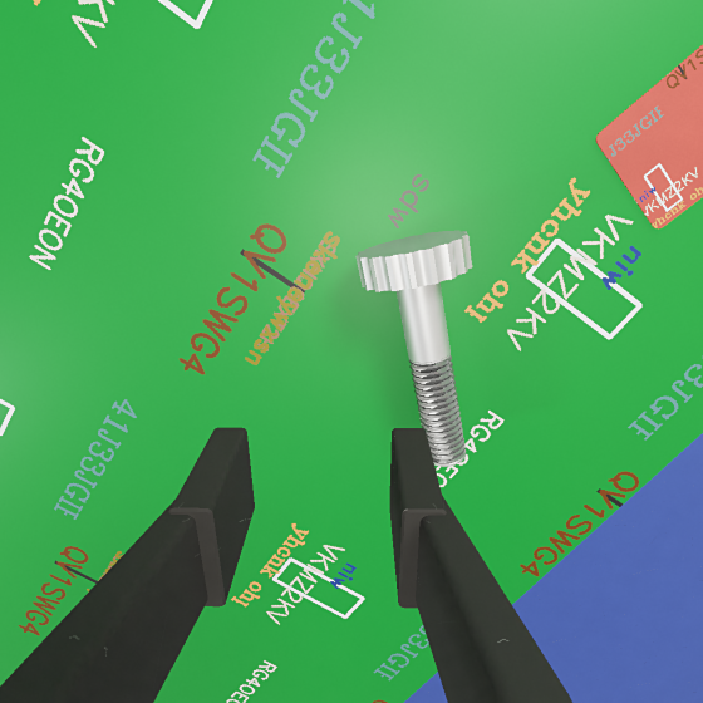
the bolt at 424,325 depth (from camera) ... 7.9 inches
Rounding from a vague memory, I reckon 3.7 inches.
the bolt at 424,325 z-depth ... 7.9 inches
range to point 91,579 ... 11.8 inches
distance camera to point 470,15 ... 7.5 inches
